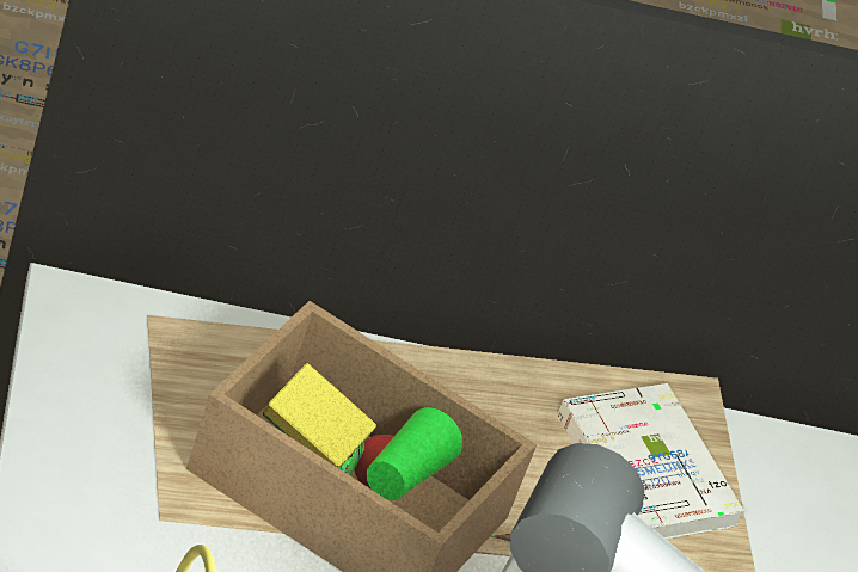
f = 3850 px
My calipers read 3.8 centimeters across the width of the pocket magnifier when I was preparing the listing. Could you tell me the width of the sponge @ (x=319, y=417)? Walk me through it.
Depth ≈ 409.7 cm
Opposite edges: (298, 442), (341, 394)
Apparent span = sqrt((341 - 298)^2 + (442 - 394)^2) = 64 px
Real span = depth * apparent span / focal length = 409.7 * 64 / 3850 = 6.8 cm
